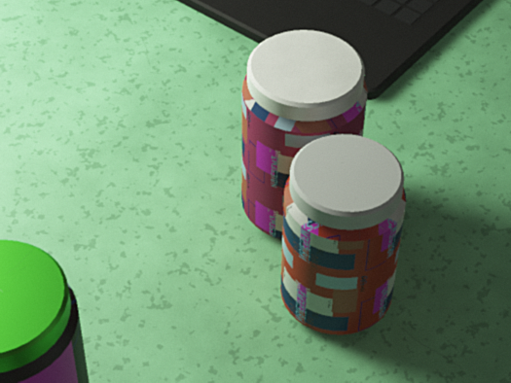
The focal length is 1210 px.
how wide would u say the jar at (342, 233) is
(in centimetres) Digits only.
6.9
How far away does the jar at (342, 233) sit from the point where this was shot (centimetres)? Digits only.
68.9
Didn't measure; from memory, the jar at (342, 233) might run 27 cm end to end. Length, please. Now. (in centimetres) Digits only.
12.6
